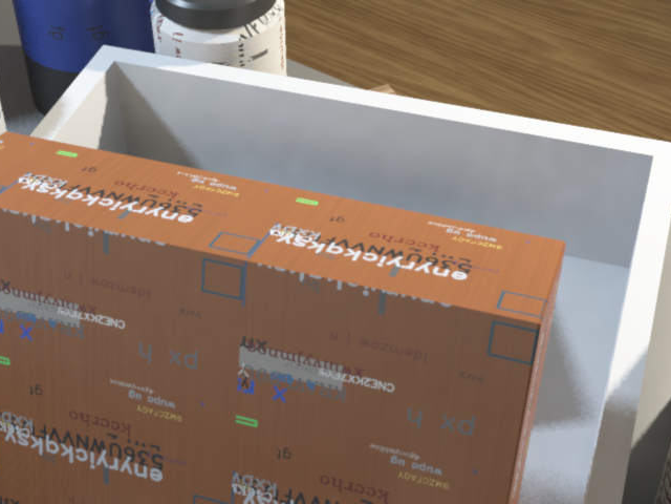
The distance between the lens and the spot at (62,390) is 42 cm.
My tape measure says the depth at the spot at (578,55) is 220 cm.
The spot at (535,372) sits 38.2 cm from the camera.
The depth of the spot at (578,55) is 220 cm.
